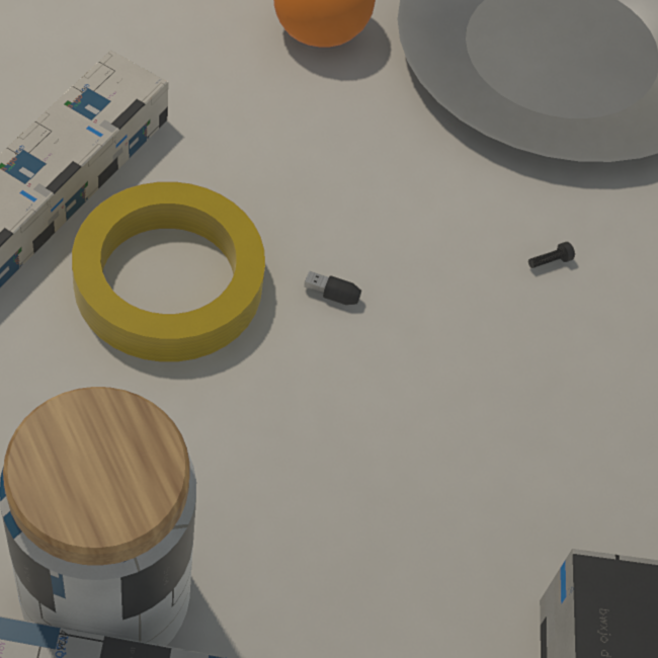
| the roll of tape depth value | 73.8cm. |
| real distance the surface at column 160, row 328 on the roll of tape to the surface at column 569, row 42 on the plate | 35.3cm. |
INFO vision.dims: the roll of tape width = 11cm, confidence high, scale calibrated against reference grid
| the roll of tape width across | 11cm. |
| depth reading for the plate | 91.8cm. |
